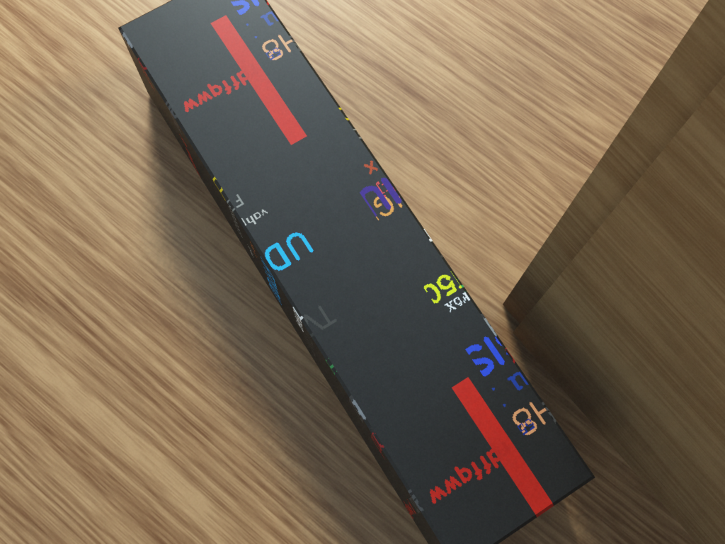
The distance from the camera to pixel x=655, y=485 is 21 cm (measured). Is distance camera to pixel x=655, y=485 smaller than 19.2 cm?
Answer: No.
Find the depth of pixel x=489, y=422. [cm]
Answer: 18.5 cm.
